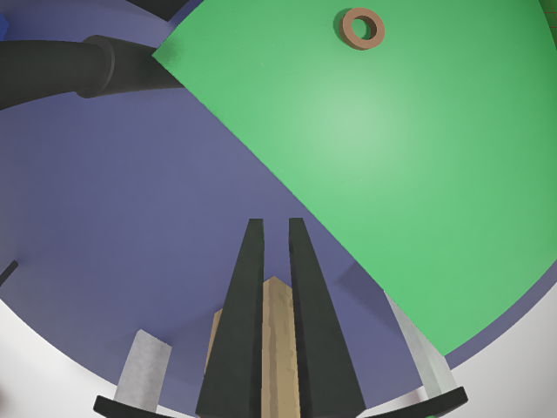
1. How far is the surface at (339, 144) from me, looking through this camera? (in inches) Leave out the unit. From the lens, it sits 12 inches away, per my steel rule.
12
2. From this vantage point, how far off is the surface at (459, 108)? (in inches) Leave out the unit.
11
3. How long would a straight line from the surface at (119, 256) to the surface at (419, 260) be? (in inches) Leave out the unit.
57
